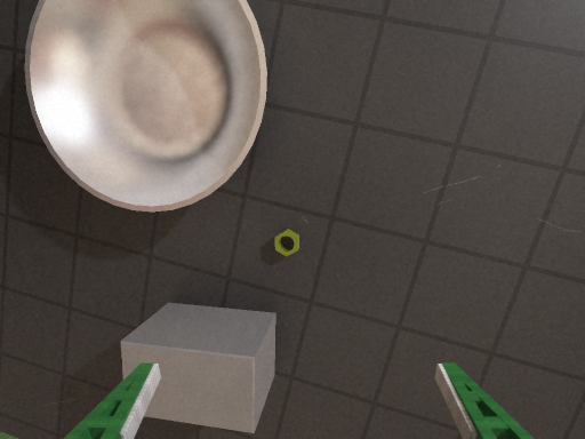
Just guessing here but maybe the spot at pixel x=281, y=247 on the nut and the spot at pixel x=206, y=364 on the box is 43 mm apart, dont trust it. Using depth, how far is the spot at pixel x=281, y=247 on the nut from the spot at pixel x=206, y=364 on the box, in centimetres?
7.1 centimeters
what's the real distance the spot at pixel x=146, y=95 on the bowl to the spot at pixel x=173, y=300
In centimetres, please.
12.3 centimeters
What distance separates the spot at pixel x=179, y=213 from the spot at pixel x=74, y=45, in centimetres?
10.4 centimeters
